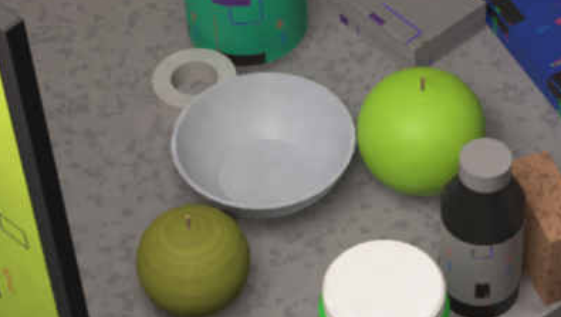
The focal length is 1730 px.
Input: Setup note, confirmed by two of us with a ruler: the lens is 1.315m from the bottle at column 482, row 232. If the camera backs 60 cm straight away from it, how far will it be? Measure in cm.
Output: 191.5 cm
